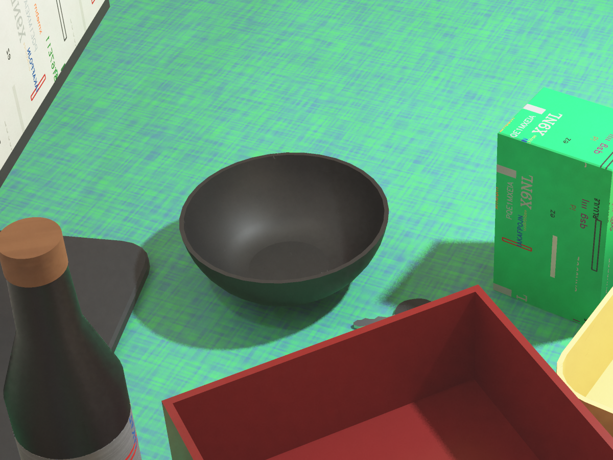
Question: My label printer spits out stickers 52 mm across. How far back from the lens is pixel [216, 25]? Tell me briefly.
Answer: The scene depth at pixel [216, 25] is 1227 mm.

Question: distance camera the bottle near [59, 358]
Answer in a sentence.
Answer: The bottle near [59, 358] has a depth from the camera of 662 mm.

